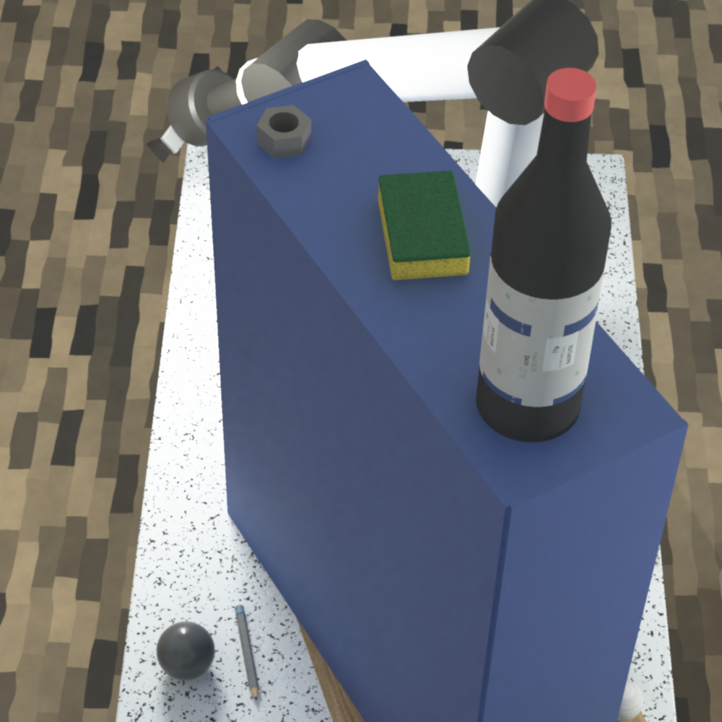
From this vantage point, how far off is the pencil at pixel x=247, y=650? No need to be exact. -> 73 inches.
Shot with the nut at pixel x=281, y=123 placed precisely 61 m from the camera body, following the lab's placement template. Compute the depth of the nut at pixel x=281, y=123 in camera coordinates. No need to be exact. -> Roughly 61 inches. The 61 m figure must have the wrong number or unit.
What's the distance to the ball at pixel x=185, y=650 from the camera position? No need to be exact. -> 71 inches.
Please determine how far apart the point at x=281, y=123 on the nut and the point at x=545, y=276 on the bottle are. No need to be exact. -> 16 inches.
